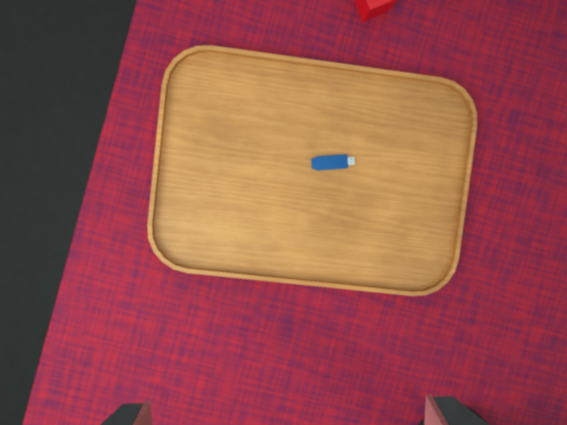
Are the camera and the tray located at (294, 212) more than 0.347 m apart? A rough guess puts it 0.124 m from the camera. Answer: yes
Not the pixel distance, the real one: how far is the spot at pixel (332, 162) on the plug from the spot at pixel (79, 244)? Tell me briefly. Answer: Looks like 0.263 m.
